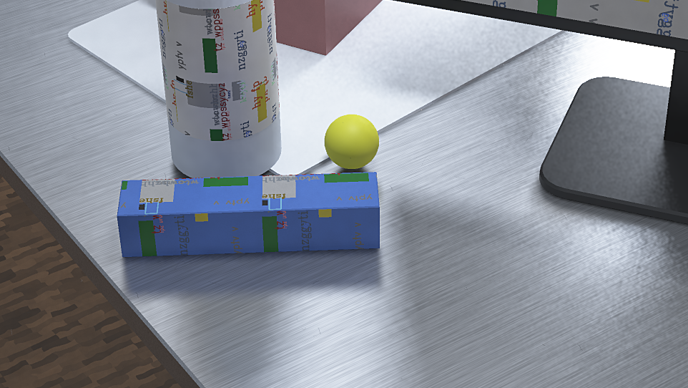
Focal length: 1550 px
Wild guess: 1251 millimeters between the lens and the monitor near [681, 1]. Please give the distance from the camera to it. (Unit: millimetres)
1141 millimeters.

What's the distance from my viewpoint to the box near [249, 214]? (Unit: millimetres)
1117 millimeters.

